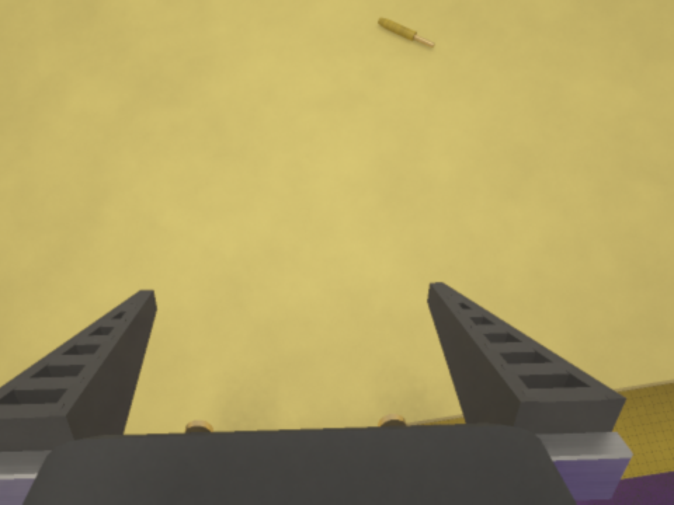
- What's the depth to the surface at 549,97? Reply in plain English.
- That's 14.8 inches.
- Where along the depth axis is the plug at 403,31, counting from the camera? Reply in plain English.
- The camera is 15.4 inches from the plug at 403,31.
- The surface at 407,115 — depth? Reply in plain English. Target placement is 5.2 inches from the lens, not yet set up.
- Roughly 14.8 inches.
